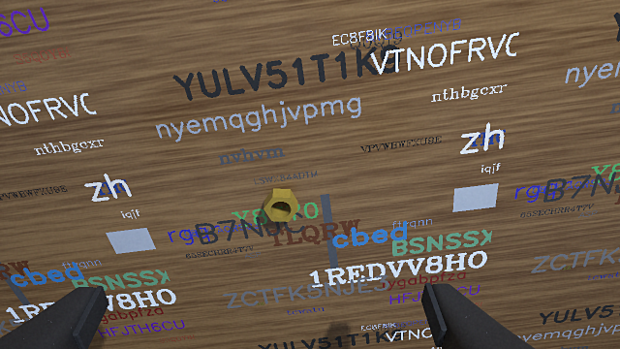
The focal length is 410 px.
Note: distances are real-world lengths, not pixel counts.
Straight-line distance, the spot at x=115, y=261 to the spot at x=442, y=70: 170 mm.
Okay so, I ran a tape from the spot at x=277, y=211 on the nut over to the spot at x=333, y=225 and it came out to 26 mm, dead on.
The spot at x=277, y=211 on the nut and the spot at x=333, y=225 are 26 mm apart.
